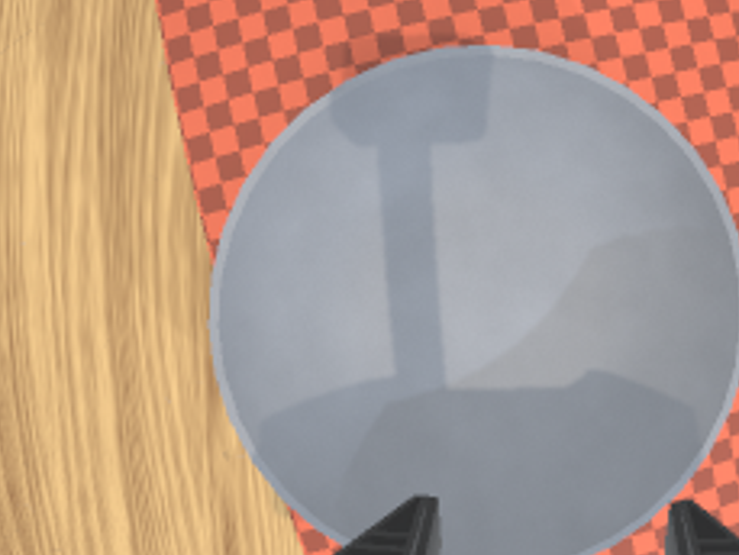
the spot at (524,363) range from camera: 26.3cm
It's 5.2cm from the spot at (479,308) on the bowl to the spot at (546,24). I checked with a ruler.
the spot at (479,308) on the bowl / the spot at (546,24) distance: 5.2cm
